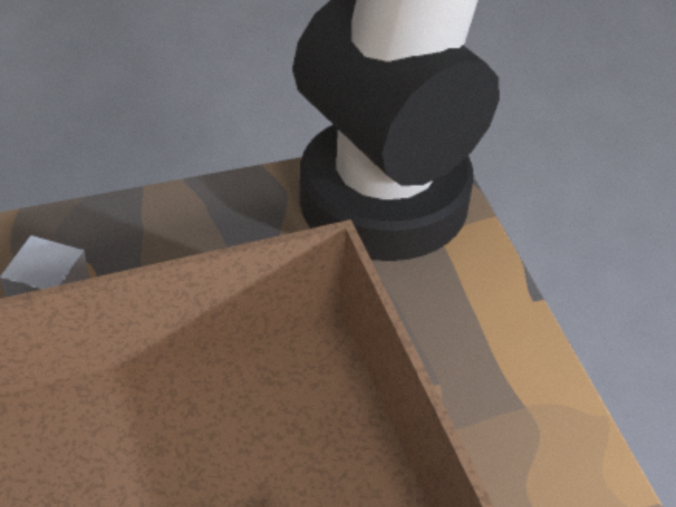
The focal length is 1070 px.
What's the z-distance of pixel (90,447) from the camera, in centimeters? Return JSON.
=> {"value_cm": 56.8}
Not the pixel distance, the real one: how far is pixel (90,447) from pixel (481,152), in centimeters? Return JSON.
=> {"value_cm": 140.5}
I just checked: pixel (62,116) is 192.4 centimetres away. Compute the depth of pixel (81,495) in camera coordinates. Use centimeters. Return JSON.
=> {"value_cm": 54.8}
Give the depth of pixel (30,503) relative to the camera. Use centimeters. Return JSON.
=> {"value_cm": 54.4}
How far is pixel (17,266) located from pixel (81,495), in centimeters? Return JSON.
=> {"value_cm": 14.3}
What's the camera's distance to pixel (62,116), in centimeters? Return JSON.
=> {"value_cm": 192.4}
